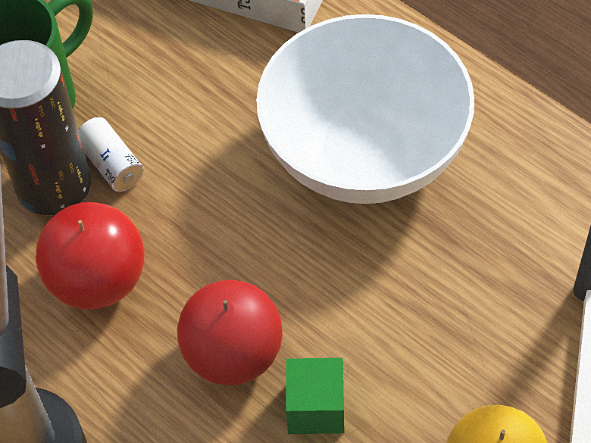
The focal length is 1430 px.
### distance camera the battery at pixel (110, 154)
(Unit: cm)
98.4 centimeters

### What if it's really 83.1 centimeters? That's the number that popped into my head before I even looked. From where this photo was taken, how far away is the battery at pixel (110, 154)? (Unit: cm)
98.4 centimeters

